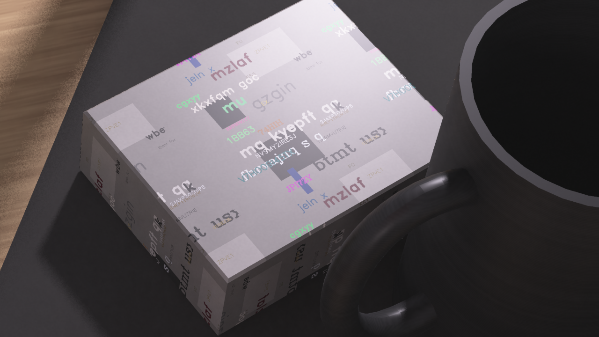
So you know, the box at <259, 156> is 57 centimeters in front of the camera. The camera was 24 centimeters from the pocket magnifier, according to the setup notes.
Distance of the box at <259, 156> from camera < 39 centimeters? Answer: No
